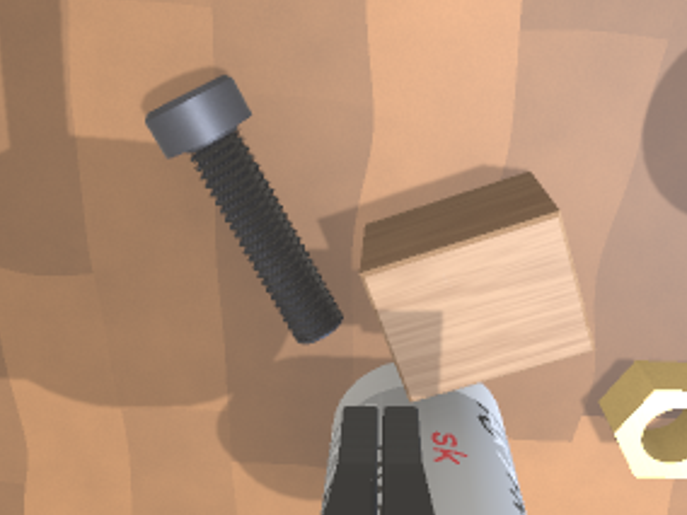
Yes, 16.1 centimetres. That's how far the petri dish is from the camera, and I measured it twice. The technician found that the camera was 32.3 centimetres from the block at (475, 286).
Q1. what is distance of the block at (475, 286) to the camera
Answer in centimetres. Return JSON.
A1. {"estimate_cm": 32.3}

